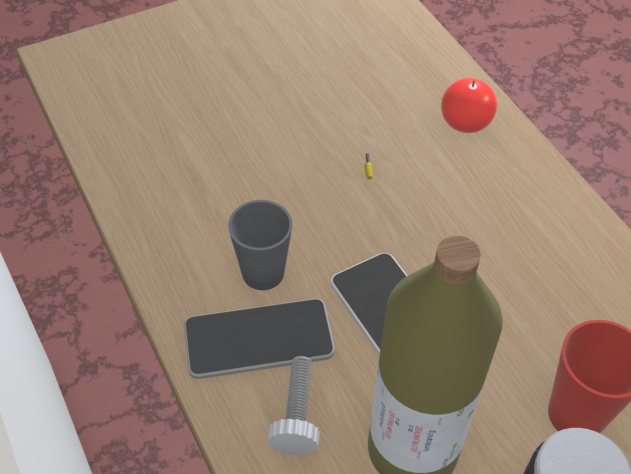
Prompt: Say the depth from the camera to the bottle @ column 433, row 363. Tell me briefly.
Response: Roughly 644 mm from the viewpoint.

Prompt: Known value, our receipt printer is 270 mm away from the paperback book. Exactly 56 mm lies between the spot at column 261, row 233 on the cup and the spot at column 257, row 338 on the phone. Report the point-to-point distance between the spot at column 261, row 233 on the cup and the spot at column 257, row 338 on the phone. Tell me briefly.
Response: 56 mm, going by the figure you gave.

